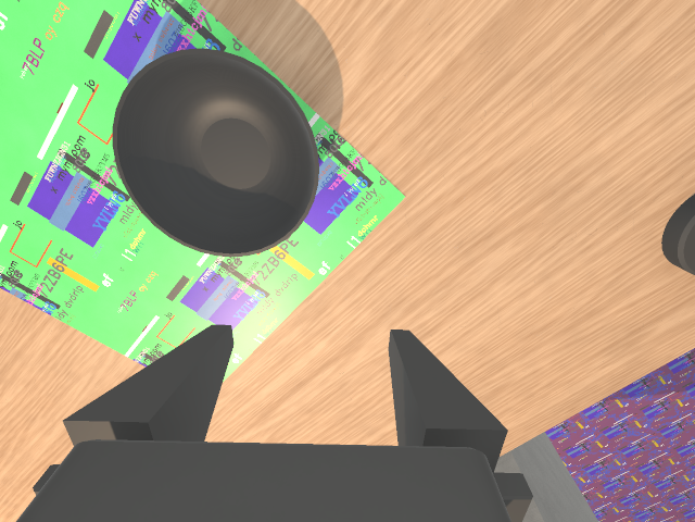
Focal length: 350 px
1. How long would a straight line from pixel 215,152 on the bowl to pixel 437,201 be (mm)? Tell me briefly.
Roughly 198 millimeters.
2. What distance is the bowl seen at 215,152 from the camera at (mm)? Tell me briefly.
Around 291 millimeters.
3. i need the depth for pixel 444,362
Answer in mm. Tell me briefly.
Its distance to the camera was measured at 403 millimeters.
The depth is 403 millimeters.
